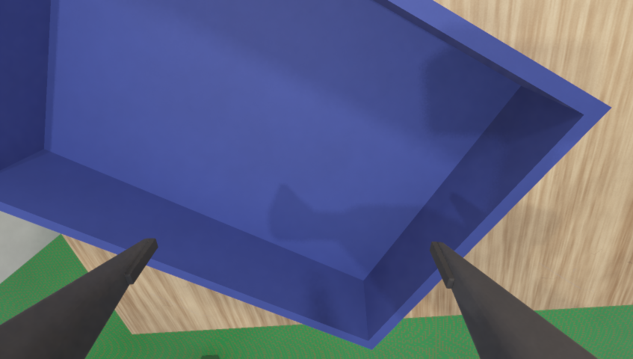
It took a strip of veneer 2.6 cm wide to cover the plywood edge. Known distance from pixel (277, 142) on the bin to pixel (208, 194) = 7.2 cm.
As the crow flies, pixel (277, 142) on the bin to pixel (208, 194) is 7.2 cm.
